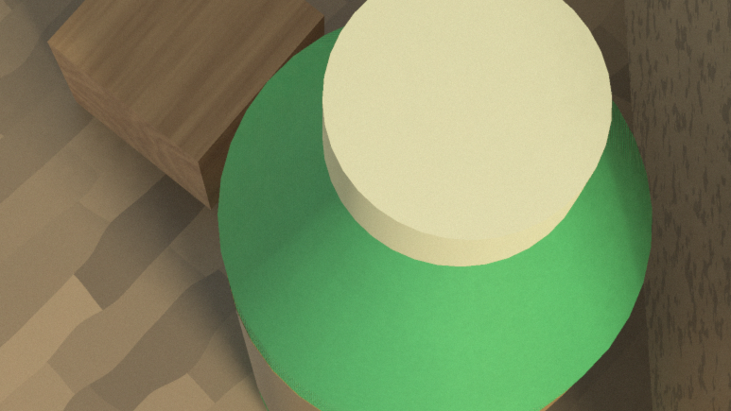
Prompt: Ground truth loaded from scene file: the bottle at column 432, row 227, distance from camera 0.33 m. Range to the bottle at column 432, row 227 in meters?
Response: 0.33

